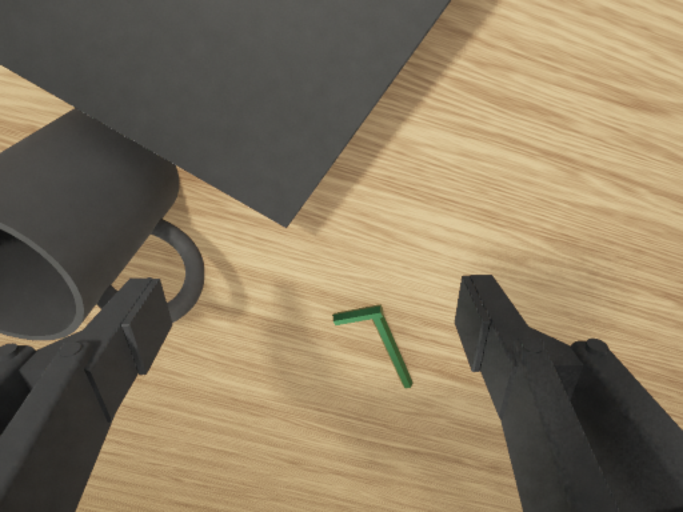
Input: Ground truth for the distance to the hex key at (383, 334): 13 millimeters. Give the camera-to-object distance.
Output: Roughly 281 millimeters. The 13 millimeters figure must have the wrong number or unit.
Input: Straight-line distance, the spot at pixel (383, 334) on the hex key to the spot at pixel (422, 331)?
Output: roughly 28 millimeters
